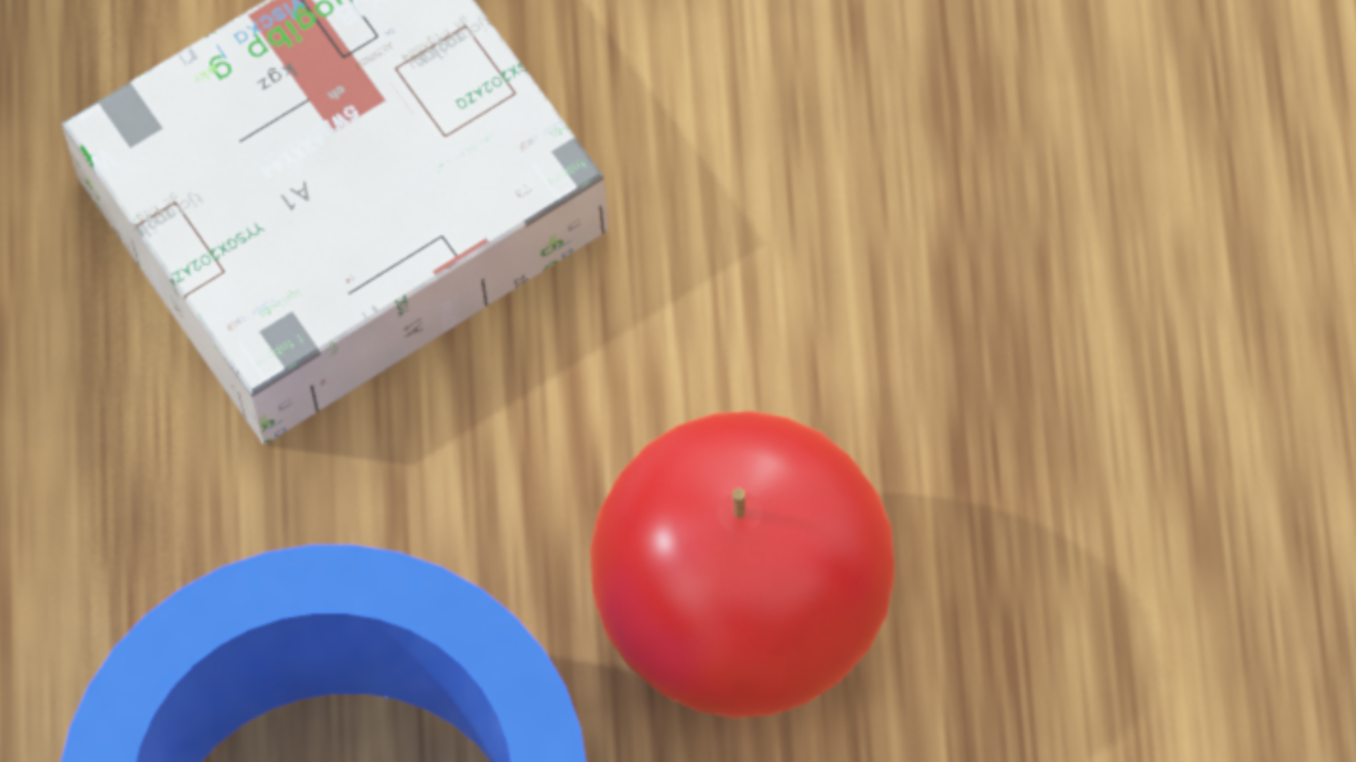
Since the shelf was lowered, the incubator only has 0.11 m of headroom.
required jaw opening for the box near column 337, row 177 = 0.09 m
